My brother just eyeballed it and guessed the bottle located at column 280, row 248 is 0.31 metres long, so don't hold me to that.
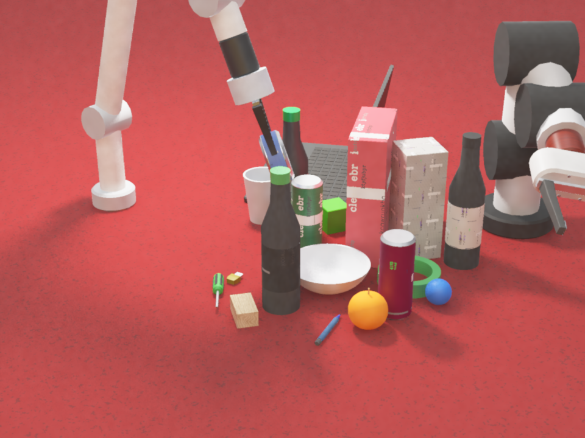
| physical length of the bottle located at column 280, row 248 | 0.24 metres |
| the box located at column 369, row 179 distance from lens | 1.53 metres |
